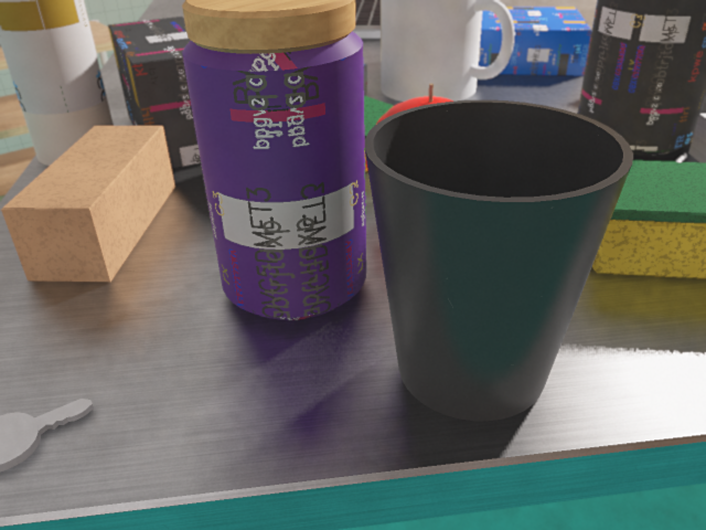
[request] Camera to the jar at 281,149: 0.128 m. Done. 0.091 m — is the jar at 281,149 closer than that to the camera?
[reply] no
